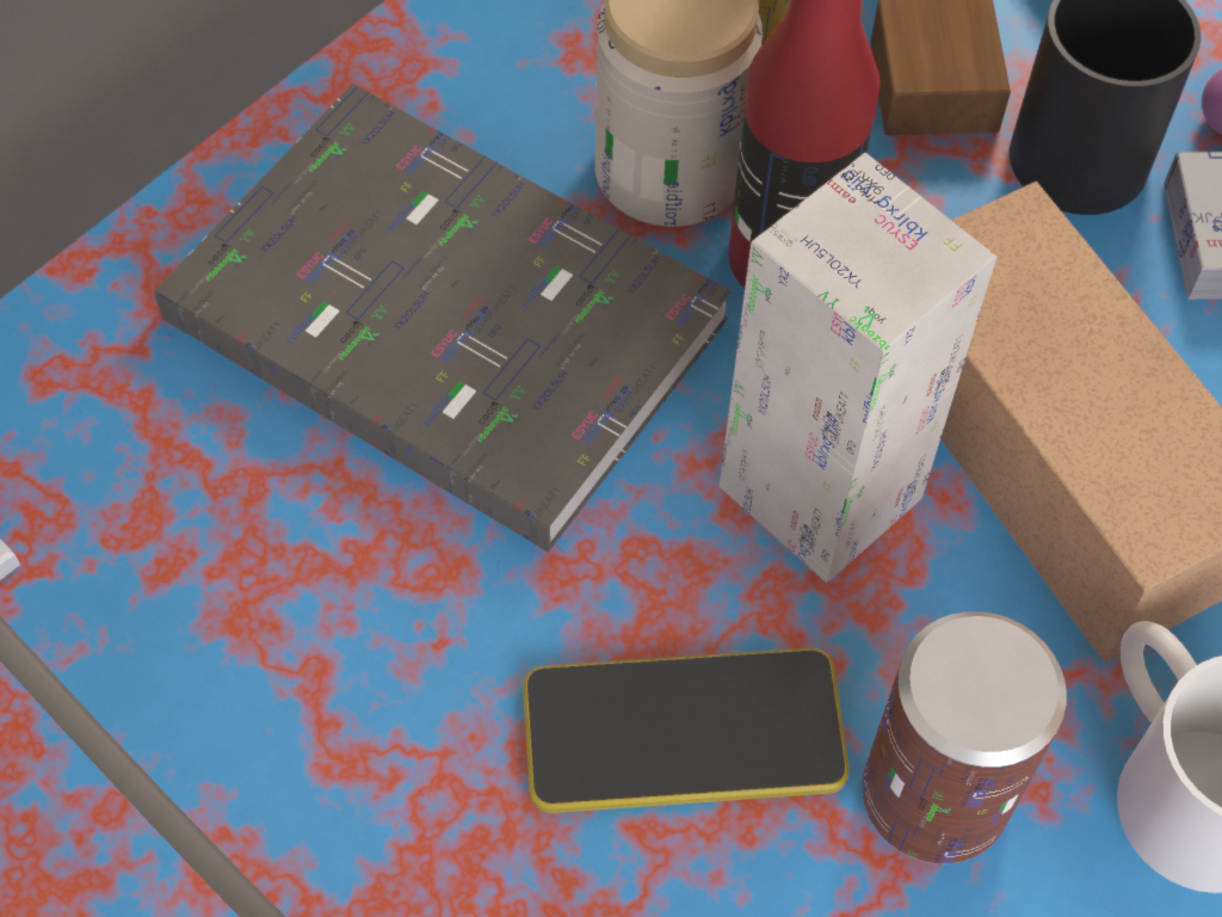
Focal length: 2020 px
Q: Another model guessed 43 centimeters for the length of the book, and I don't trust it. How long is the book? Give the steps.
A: Depth: about 100.4 cm
Edges: (253, 188), (645, 425)
Span in the image = sqrt((645 - 253)^2 + (425 - 188)^2) = 458 px
Actual span = depth * span in the image / focal length = 100.4 * 458 / 2020 = 22.8 cm
